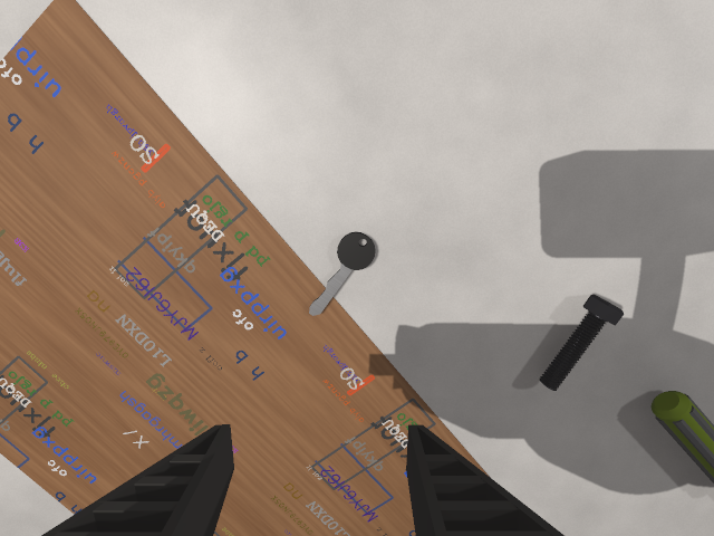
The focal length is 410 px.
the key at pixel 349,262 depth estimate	20.2 centimetres.
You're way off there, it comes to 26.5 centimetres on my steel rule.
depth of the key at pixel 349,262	26.5 centimetres.
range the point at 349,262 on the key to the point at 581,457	23 centimetres.
